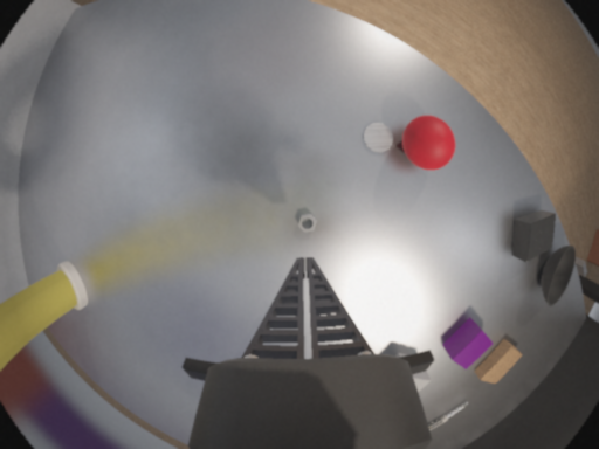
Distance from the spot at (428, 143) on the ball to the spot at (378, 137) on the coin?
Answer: roughly 4.6 cm
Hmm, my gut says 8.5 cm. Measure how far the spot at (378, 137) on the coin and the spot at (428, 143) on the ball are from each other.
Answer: My estimate is 4.6 cm.
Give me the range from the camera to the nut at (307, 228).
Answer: 17.4 cm, roughly.
